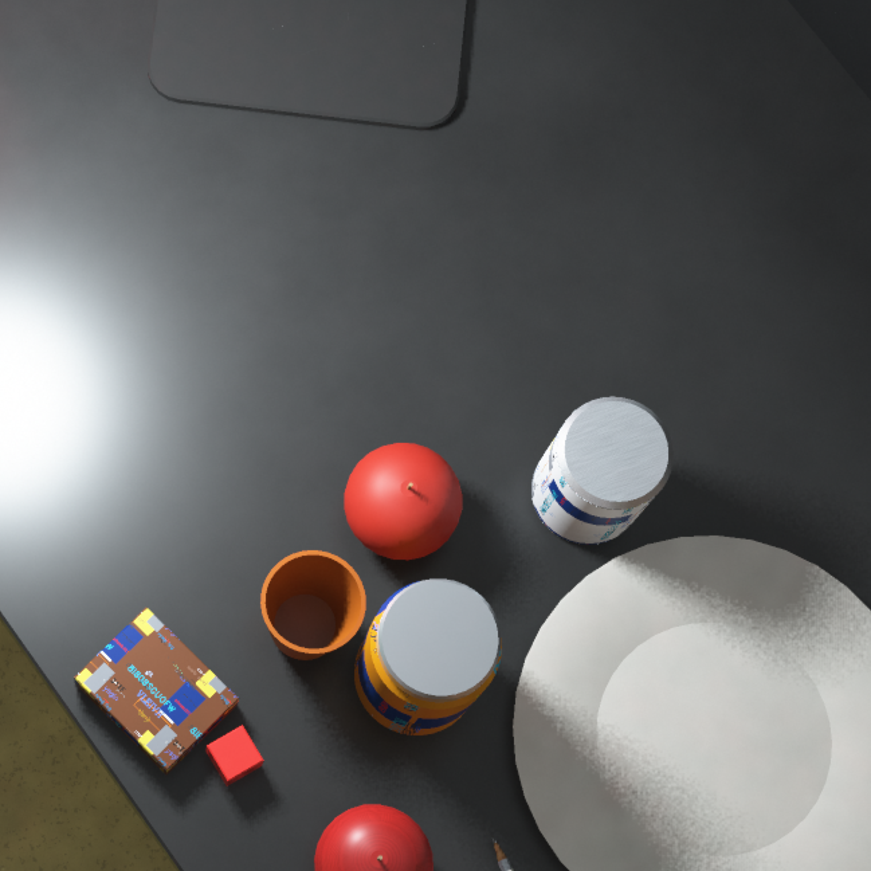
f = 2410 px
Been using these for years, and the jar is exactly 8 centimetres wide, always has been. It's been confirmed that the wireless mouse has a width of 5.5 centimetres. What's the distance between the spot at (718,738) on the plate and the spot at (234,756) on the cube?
33 centimetres

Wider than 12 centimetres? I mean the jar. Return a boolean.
false

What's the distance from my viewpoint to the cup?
164 centimetres

